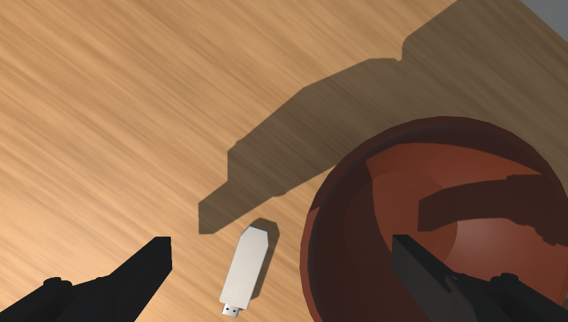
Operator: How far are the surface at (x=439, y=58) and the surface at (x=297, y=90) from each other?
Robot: 7.2 centimetres.
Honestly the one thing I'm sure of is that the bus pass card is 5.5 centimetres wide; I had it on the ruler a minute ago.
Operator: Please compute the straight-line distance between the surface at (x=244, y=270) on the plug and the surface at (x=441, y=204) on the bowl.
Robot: 10.4 centimetres.
